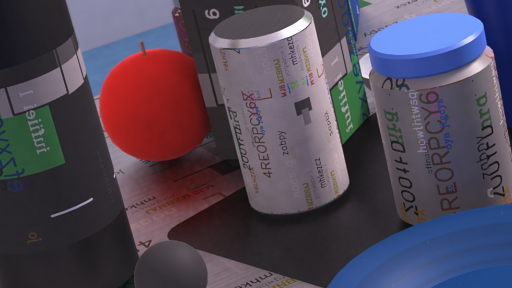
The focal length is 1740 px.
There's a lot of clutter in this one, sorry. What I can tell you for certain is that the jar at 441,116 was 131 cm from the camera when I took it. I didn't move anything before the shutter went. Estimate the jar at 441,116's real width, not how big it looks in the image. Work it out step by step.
Depth = 131.0 cm (as stated)
Endpoints: (380, 128), (502, 102)
Size in pixels = √((502 − 380)² + (128 − 102)²) = 125 px
Real size = depth × size in pixels ÷ focal length = 131.0 × 125 ÷ 1740 = 9.4 cm
